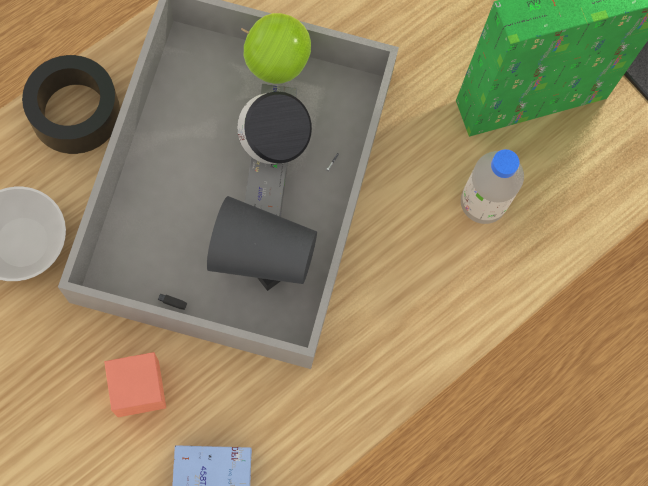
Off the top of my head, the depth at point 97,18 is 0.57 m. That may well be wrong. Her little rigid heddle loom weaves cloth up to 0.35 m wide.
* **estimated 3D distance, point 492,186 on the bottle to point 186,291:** 0.38 m
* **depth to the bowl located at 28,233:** 1.36 m
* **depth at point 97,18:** 2.17 m
